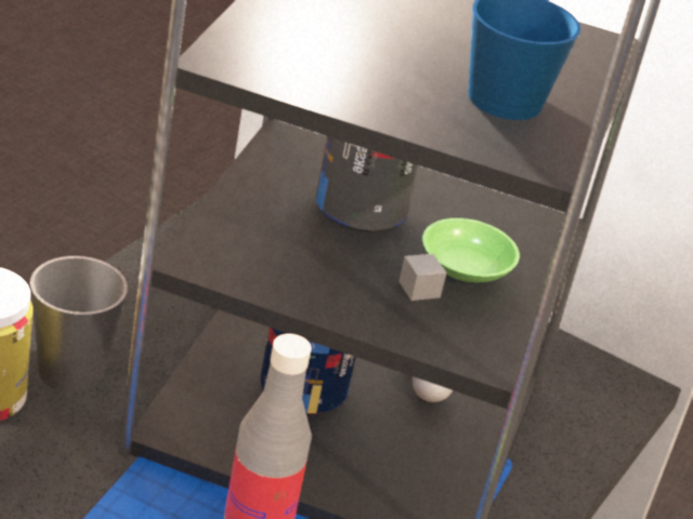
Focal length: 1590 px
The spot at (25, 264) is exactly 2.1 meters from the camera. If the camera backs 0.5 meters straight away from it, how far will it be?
2.6 meters
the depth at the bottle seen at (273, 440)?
roughly 0.97 meters
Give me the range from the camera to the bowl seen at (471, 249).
roughly 1.09 meters
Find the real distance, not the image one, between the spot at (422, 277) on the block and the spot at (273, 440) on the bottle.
roughly 0.15 meters
